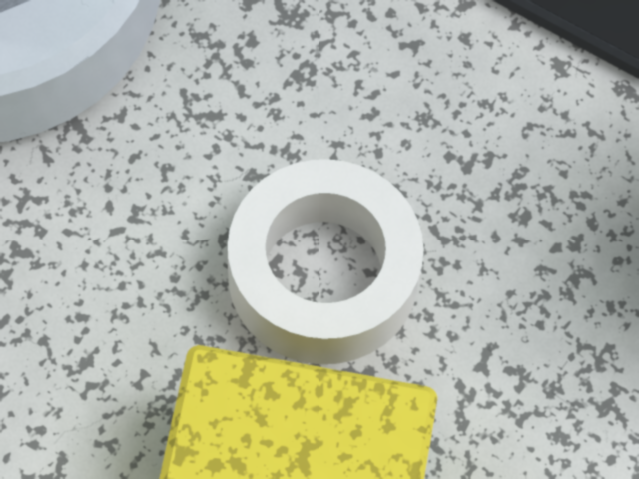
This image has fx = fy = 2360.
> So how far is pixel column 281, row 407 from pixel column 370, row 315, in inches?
1.8 inches
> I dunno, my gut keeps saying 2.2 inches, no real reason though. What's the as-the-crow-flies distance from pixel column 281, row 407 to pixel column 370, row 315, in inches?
1.8 inches
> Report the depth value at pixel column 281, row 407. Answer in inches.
22.9 inches
